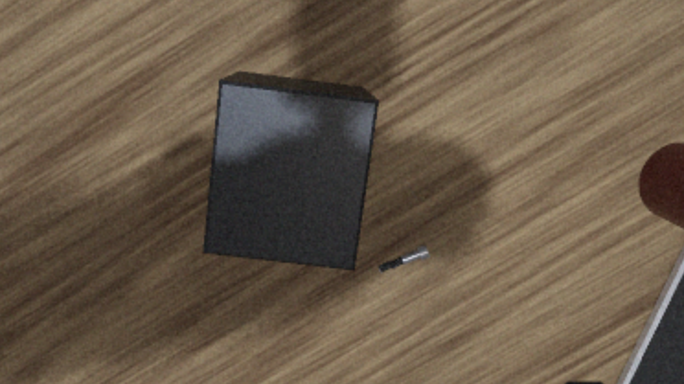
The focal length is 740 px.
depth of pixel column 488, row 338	15 inches
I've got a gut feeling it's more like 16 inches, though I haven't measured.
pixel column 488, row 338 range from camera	15 inches
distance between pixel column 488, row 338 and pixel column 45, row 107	10 inches
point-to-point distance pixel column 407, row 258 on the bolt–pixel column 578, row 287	4 inches
